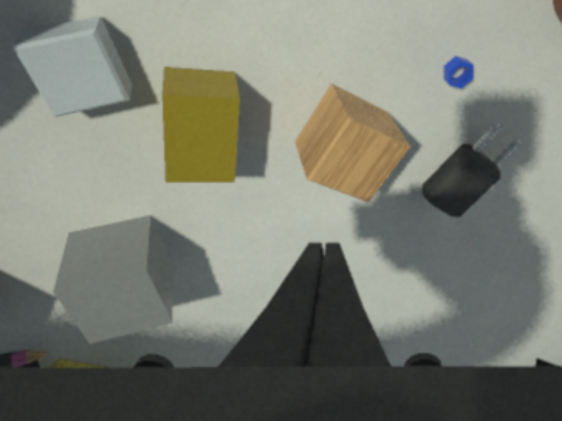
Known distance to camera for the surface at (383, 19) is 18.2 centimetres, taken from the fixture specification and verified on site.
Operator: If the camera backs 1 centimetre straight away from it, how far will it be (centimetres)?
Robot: 19.2 centimetres.
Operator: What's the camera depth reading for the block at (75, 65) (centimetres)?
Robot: 16.7 centimetres.
